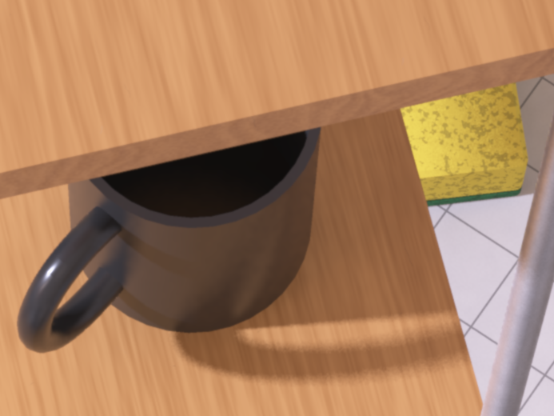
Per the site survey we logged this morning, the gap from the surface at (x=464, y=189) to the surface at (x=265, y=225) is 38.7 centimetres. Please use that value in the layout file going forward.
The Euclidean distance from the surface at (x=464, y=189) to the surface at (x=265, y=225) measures 38.7 centimetres.
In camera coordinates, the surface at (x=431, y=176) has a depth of 142.8 centimetres.
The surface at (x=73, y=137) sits 84.3 centimetres from the camera.
